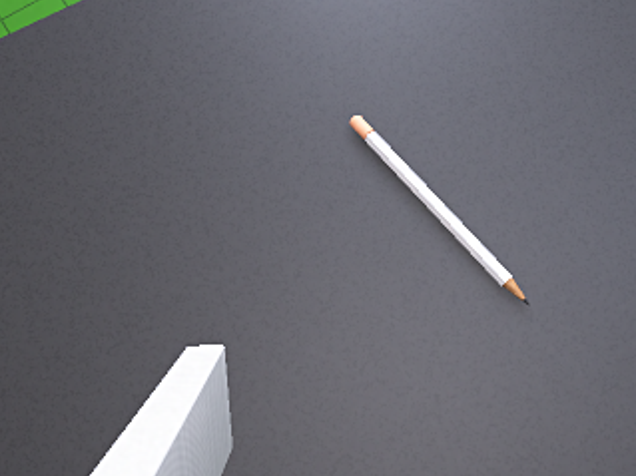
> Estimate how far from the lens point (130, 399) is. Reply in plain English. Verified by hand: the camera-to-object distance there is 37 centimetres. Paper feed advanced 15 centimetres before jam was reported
That's given as 37 centimetres.
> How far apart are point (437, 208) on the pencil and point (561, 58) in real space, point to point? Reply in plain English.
Straight line: 11.5 centimetres.
